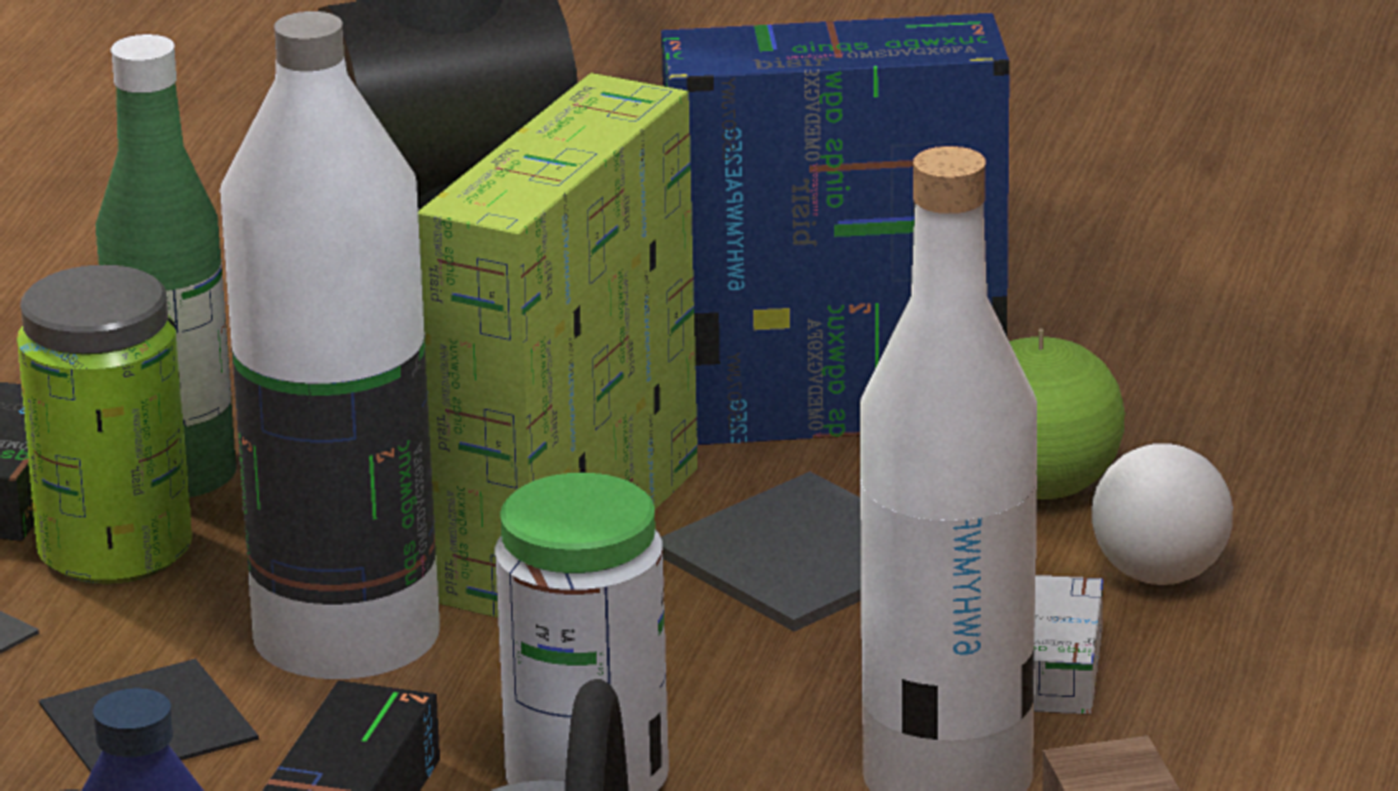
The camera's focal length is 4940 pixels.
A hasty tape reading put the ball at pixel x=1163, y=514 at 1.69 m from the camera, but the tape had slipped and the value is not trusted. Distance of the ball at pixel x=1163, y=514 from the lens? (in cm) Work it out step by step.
Real span ≈ 6.5 cm
Opposite edges: (1099, 483), (1223, 544)
Apparent span = √((1223 − 1099)² + (544 − 483)²) = 138 px
Depth = focal length × real span ÷ apparent span = 4940 × 6.5 ÷ 138 = 232.7 cm
